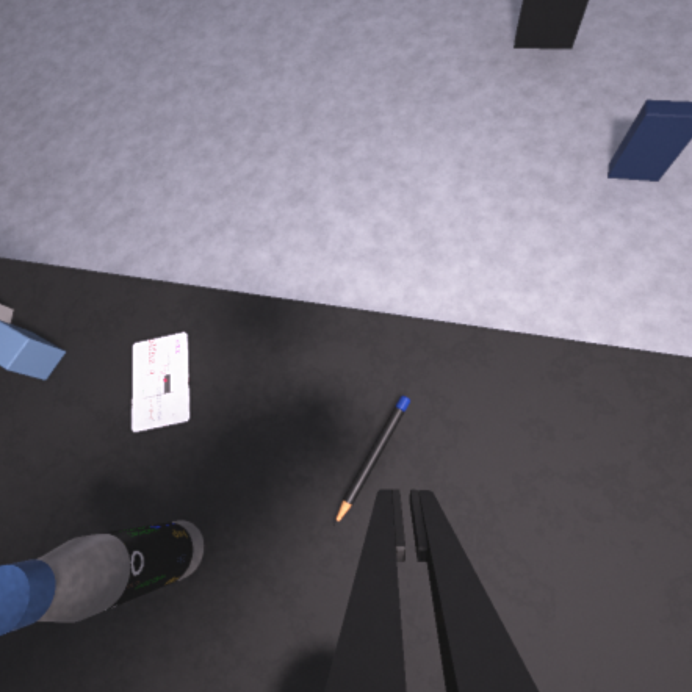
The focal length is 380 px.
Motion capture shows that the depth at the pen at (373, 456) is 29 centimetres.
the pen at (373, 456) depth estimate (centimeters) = 29
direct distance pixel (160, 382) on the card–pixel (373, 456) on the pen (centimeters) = 21
